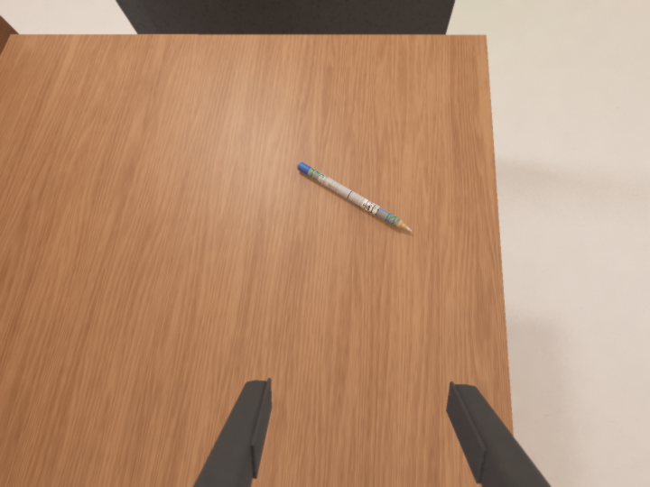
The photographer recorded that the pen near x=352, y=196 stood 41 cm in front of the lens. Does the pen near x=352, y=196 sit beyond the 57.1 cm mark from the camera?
no

